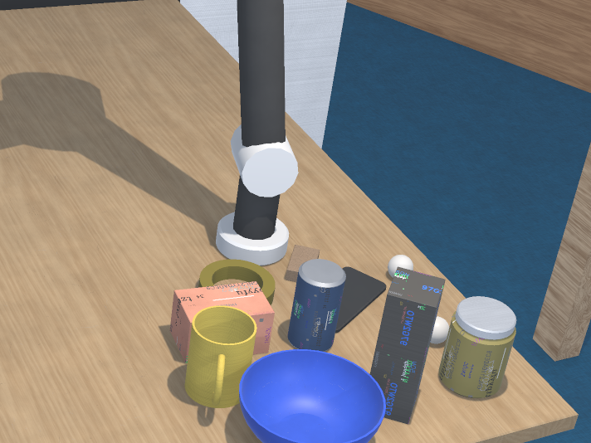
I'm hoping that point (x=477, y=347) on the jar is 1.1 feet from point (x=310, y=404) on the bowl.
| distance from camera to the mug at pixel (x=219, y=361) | 5.4 feet |
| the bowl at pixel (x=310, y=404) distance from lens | 5.7 feet |
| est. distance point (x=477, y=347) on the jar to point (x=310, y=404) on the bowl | 0.8 feet |
